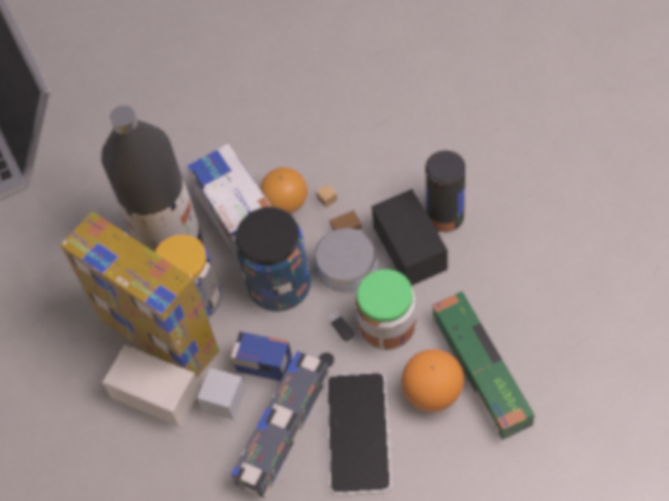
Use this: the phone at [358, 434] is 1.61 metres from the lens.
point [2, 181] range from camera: 1.84 metres
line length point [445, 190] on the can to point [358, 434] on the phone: 0.34 metres
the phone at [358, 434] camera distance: 1.61 metres
